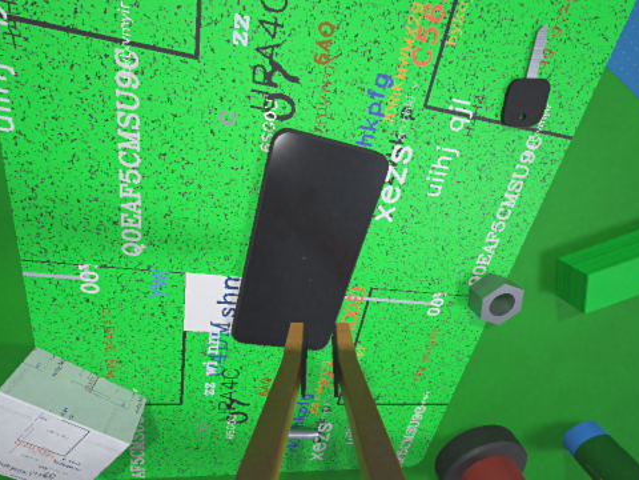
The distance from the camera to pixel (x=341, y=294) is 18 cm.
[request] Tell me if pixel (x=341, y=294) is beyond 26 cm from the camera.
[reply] nope
